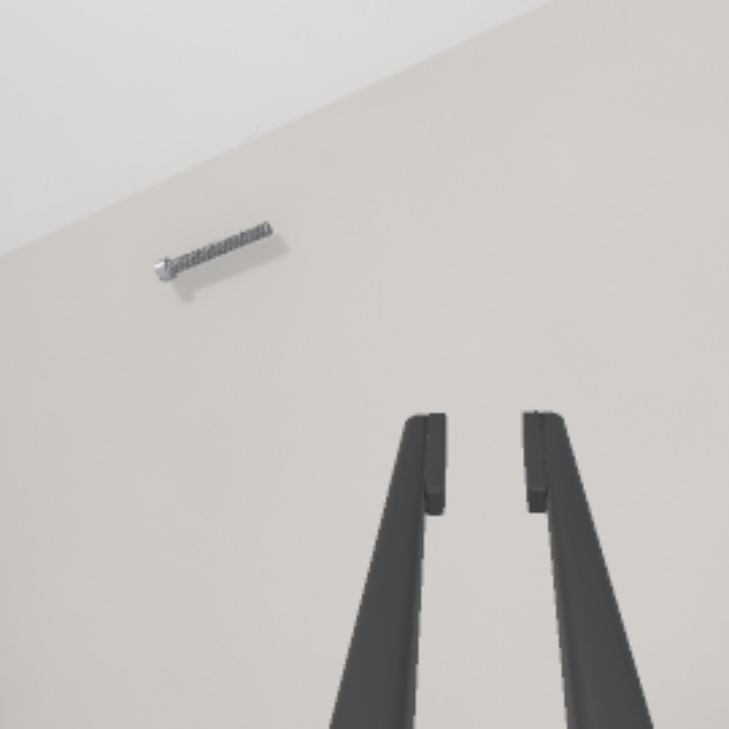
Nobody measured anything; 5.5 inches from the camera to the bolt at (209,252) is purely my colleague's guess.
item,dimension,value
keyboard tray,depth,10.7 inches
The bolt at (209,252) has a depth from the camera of 6.9 inches.
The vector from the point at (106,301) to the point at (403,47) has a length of 3.3 inches.
